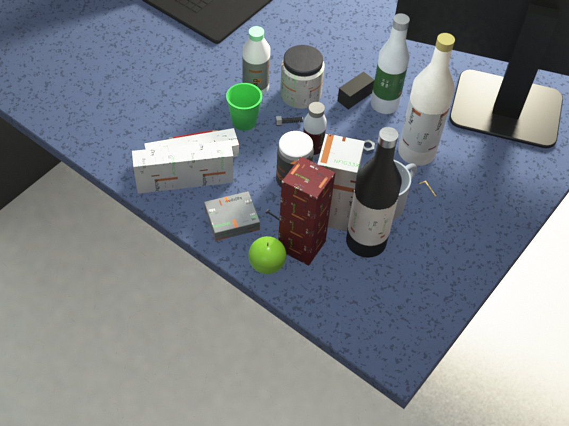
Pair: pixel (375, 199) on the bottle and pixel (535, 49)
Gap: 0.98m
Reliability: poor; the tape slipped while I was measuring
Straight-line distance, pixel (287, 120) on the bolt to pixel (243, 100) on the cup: 0.1m.
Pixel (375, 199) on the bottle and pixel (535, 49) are 0.47m apart.
